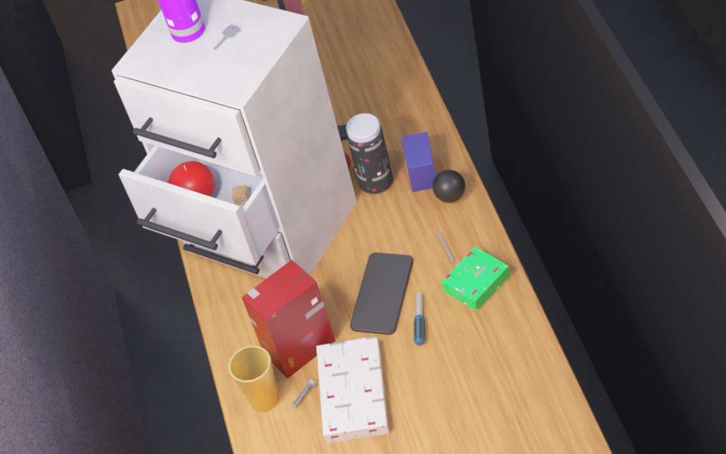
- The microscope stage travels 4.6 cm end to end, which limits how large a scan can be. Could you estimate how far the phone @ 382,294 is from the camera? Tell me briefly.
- Roughly 225 cm from the viewpoint.
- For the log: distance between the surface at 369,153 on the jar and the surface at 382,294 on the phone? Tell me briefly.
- 24 cm
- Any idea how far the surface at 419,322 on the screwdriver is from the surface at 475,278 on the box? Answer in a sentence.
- The distance is about 12 cm.
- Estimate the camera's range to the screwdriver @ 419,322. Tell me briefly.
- Depth: 219 cm.
